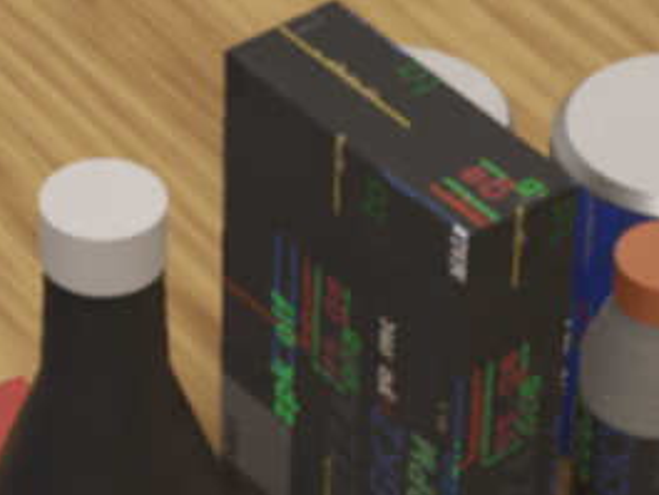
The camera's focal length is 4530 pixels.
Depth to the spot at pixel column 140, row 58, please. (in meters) 1.48
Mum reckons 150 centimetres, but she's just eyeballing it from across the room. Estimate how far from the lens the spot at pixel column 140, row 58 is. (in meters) 1.48
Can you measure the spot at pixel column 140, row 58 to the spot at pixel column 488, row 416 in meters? 0.321
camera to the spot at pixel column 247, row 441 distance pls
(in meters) 1.282
